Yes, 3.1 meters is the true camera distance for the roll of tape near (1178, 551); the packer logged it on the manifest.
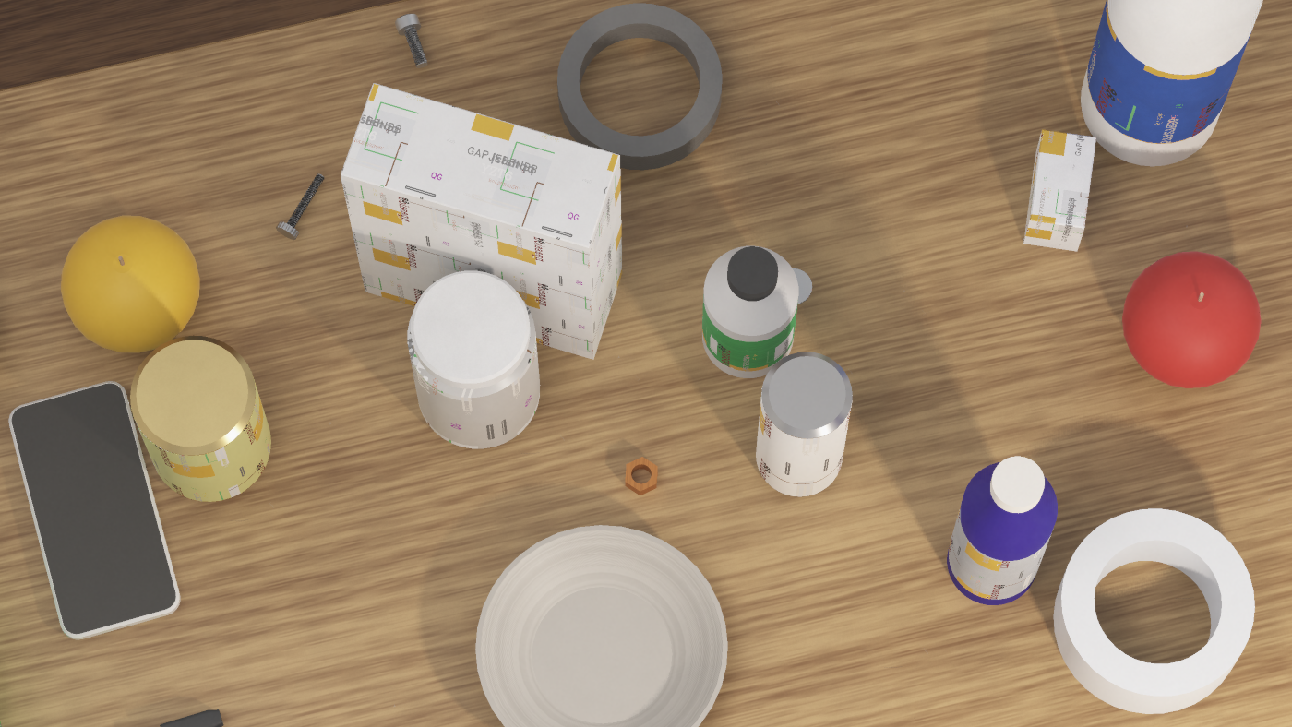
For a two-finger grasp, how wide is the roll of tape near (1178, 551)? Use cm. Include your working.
Depth = 310.0 cm (from the question)
Edges: (1067, 568), (1240, 654)
Span in the image = sqrt((1240 - 1067)^2 + (654 - 568)^2) = 193 px
Focal length ≈ 3970 px
Physical span = depth * span in the image / focal length = 310.0 * 193 / 3970 = 15.1 cm
